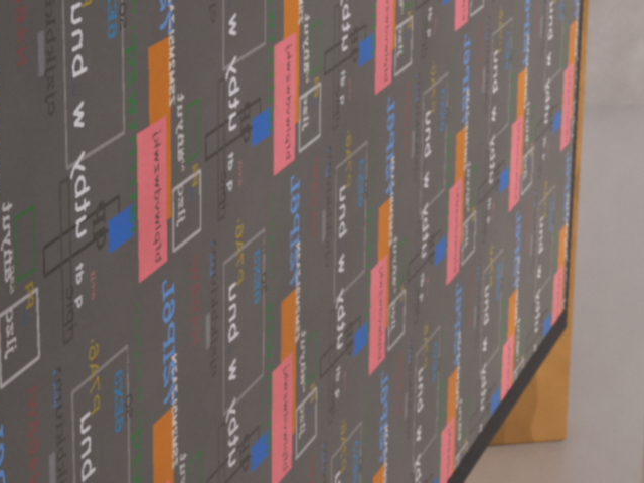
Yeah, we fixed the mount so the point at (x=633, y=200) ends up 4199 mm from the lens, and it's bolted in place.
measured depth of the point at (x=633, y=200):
4199 mm
